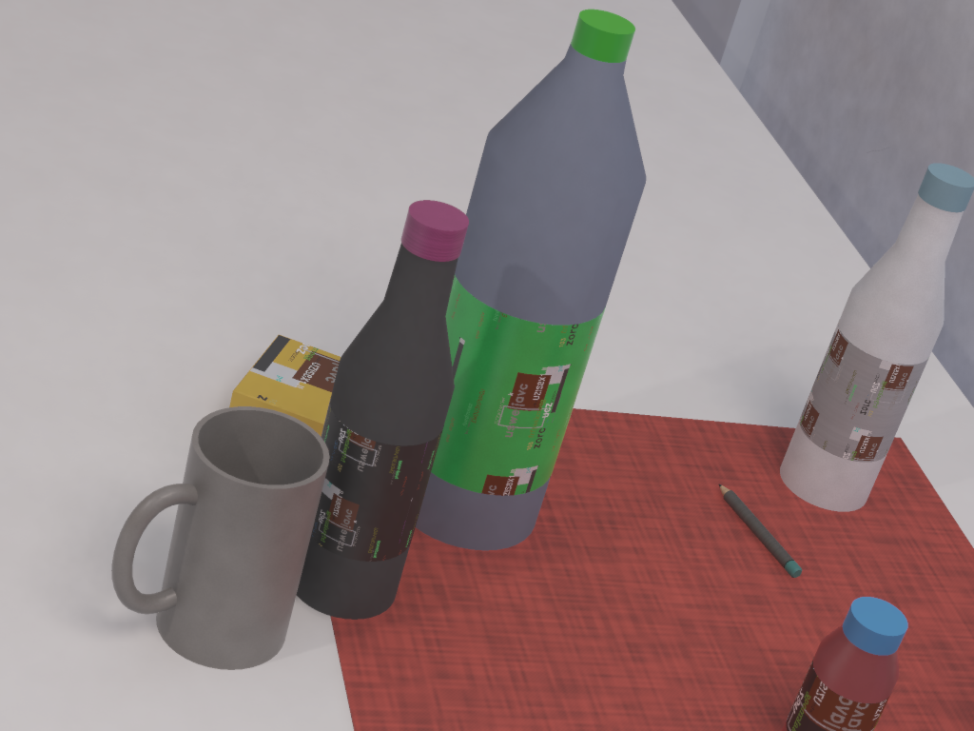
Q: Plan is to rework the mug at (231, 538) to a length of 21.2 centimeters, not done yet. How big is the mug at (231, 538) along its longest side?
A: 13 centimeters.
